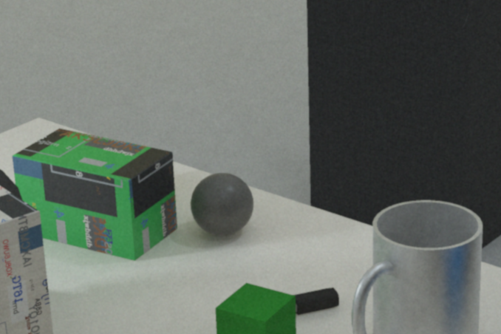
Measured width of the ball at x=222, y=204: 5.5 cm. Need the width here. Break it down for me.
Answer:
Physical size = 5.5 cm (given)
Answer: 5.5 cm
